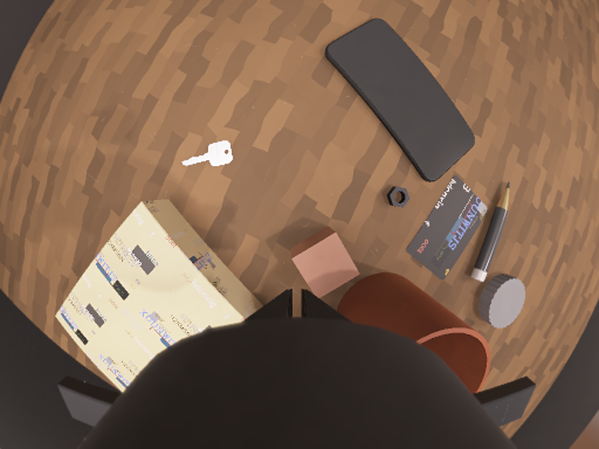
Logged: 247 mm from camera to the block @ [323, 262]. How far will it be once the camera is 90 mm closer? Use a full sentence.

That comes to 157 mm.

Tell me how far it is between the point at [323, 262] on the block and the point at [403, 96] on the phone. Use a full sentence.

The distance from the point at [323, 262] on the block to the point at [403, 96] on the phone is 196 mm.

